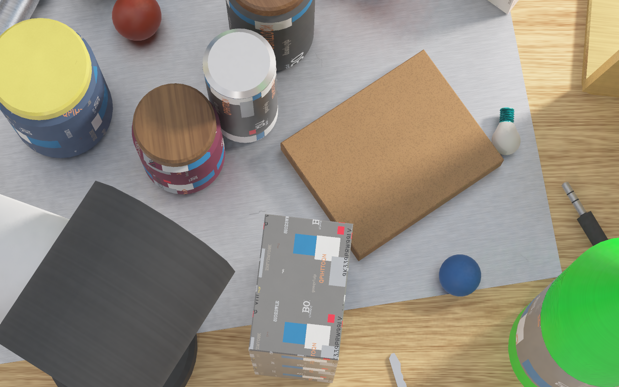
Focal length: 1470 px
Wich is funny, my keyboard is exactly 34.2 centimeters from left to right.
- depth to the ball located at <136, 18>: 116.5 centimeters
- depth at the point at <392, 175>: 115.5 centimeters
